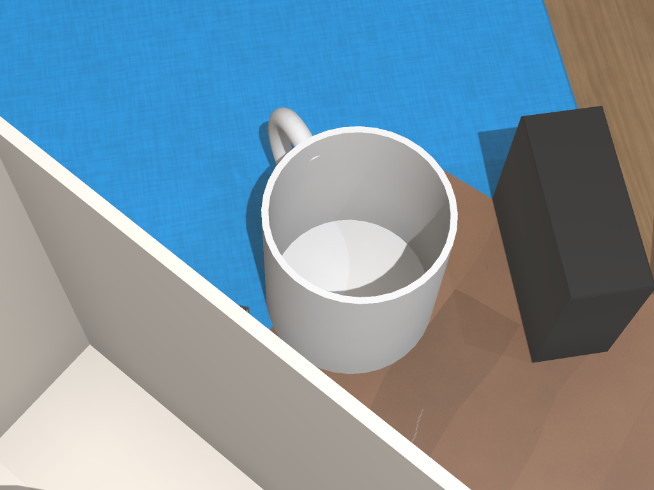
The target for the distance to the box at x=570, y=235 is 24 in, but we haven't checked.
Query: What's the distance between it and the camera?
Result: The depth is 20.1 in.
